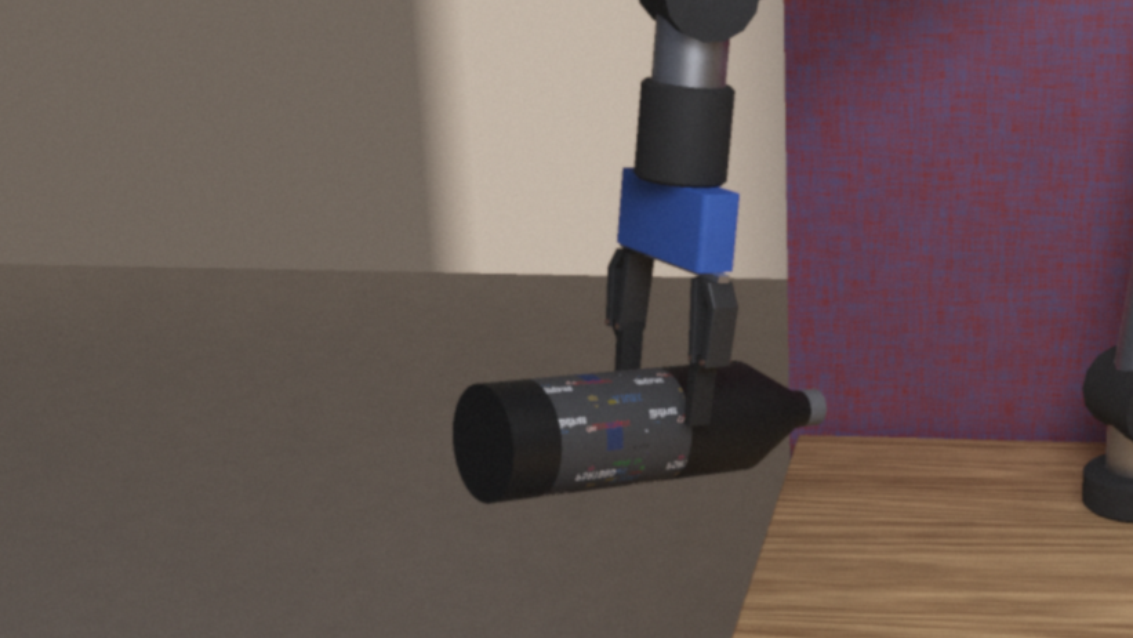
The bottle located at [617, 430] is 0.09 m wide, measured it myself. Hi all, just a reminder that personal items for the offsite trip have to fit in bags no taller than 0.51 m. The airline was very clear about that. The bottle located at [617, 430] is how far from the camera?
1.55 m from the camera.
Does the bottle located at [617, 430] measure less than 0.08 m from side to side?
no
